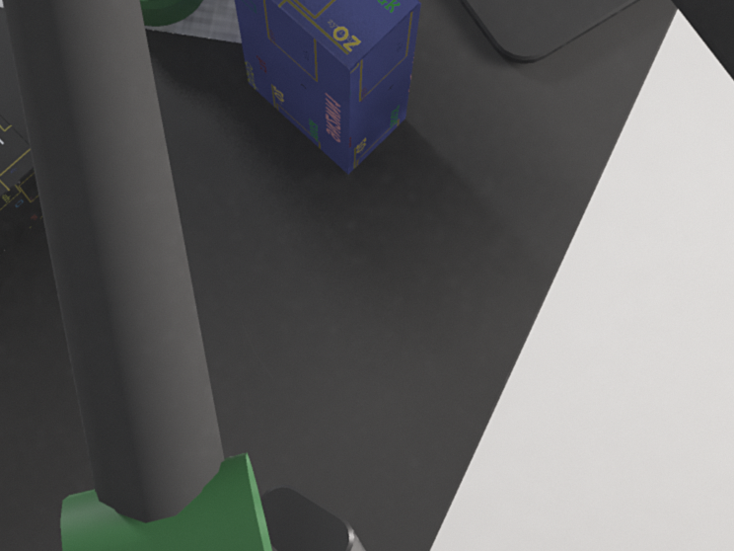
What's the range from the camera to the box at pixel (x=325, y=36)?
70 centimetres.
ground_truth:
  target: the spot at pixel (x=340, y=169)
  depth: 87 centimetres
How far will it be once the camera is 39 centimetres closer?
That would be 48 centimetres.
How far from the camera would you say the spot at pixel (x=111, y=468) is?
That's 39.8 centimetres.
